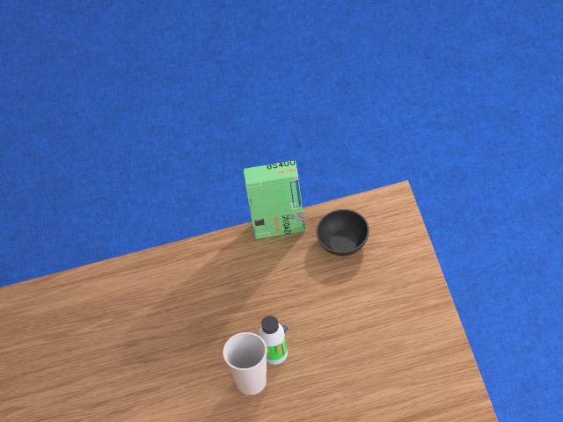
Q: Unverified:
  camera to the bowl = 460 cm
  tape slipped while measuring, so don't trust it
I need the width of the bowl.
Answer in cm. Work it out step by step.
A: Distance from the camera ≈ 351.0 cm
Edge pixels: (317, 232), (368, 232)
Span in the image = 368 - 317 = 51 px
Focal length ≈ 1890 px
Actual span = distance from the camera × span in the image / focal length = 351.0 × 51 / 1890 = 9.5 cm
